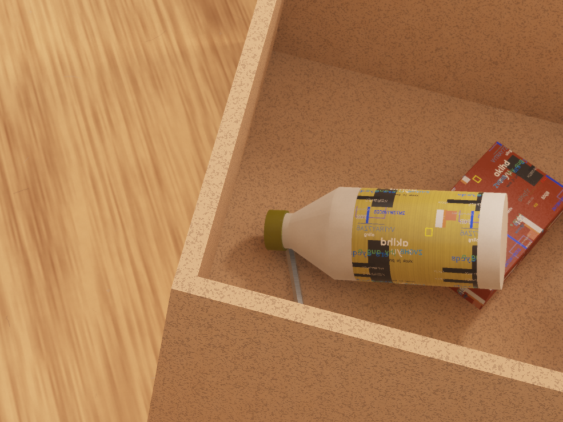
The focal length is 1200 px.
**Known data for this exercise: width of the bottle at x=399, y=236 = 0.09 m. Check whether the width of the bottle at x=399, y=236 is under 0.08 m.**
No

